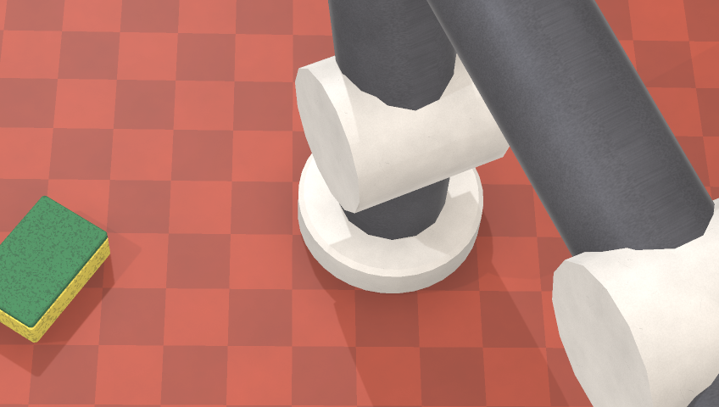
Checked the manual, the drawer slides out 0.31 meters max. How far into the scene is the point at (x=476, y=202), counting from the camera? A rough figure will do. 1.3 meters
